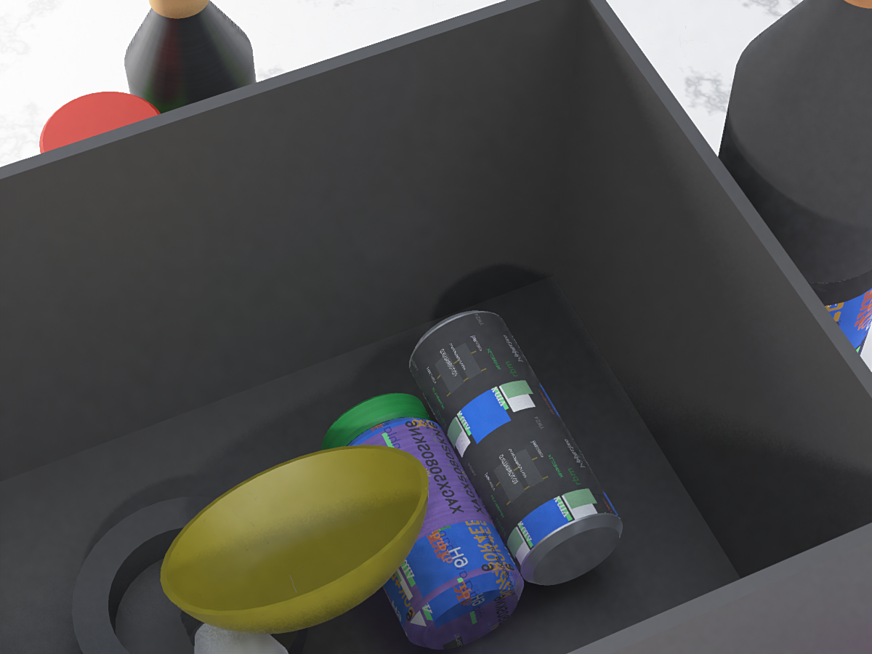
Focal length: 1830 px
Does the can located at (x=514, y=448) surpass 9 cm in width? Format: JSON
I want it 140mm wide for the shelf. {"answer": false}
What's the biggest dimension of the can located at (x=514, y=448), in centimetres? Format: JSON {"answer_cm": 14}
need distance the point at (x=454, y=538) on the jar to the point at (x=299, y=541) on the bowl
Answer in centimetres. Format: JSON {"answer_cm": 7.2}
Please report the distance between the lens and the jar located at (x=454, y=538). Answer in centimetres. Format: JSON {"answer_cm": 84}
